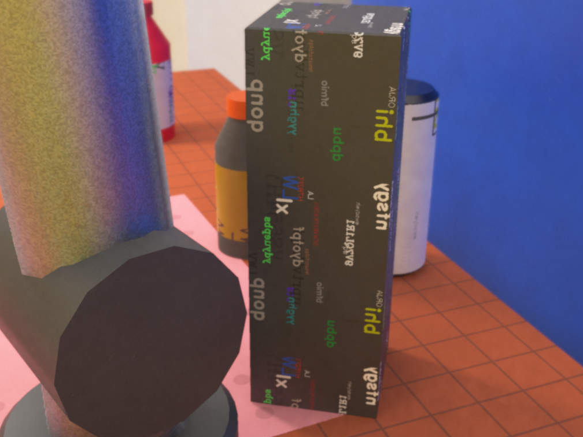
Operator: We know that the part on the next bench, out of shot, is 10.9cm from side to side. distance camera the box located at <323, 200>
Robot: approx. 37.6cm
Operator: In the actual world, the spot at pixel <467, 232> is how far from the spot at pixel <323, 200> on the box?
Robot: approx. 61.9cm
